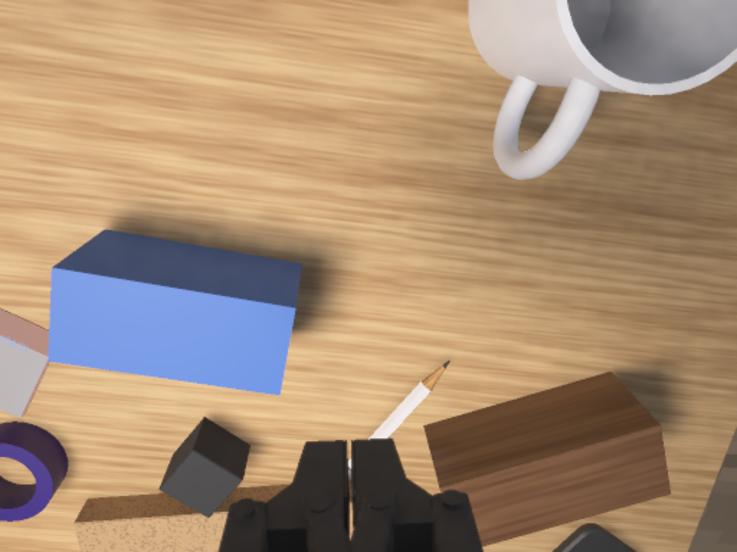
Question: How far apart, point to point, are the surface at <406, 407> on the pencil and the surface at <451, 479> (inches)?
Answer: 1.8 inches

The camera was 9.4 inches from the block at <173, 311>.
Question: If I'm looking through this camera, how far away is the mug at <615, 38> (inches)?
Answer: 9.9 inches

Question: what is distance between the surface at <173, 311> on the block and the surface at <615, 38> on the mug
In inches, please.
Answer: 8.4 inches

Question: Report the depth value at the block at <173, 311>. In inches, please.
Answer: 9.4 inches

